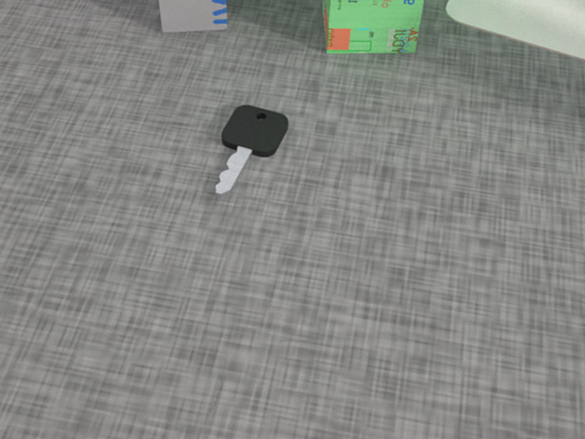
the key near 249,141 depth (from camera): 316 millimetres
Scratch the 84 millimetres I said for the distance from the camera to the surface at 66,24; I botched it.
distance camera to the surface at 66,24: 363 millimetres
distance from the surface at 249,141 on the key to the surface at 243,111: 17 millimetres
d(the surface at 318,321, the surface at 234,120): 93 millimetres
